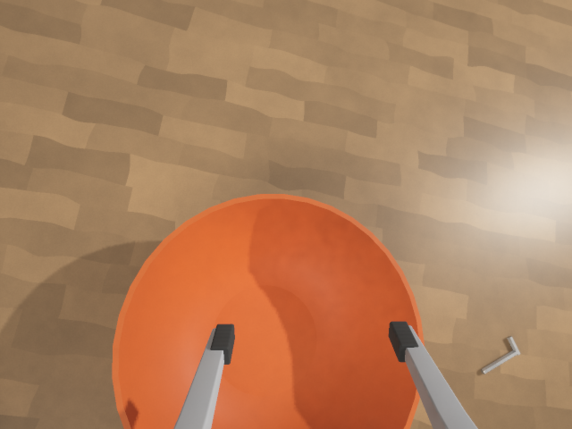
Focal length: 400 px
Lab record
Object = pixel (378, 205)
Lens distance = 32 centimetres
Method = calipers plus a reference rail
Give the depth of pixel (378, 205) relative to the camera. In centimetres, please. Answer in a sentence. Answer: Pixel (378, 205) is at a depth of 32 centimetres.
